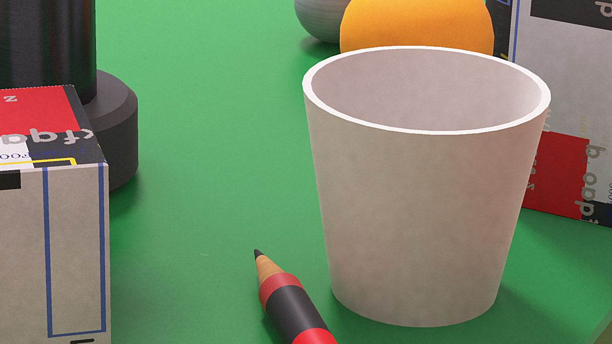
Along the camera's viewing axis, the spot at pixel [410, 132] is 565 mm out.
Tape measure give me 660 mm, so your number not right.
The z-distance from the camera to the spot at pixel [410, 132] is 660 mm.
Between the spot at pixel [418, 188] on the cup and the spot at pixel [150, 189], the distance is 192 mm.
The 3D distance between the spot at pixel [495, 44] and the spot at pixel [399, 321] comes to 310 mm.
